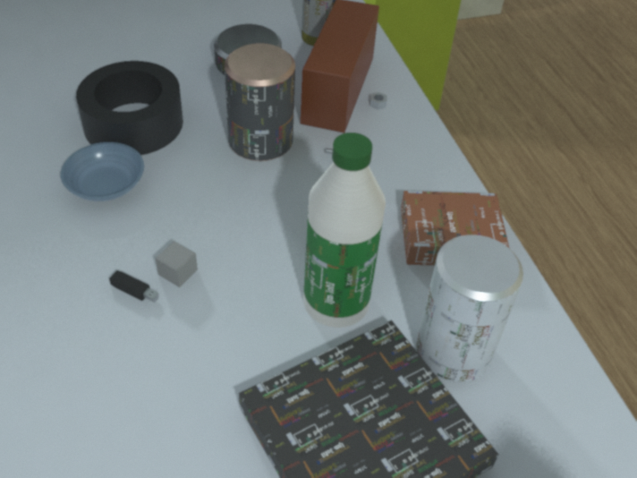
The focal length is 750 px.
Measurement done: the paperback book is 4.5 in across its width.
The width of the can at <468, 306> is 2.5 in.
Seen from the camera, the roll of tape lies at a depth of 35.1 in.
